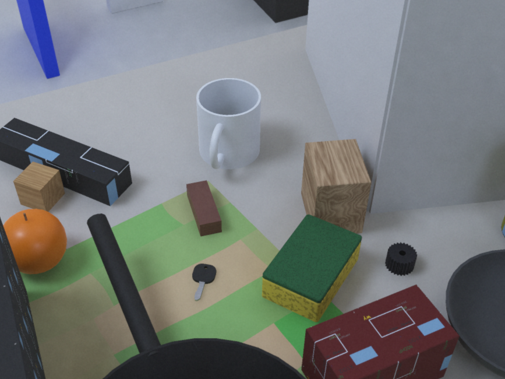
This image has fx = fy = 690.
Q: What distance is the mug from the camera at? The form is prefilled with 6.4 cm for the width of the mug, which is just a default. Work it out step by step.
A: Real size ≈ 7.7 cm
Endpoints: (198, 123), (260, 123)
Apparent size = 260 - 198 = 62 px
Distance = focal length · real size / apparent size = 690 · 7.7 / 62 = 85.7 cm
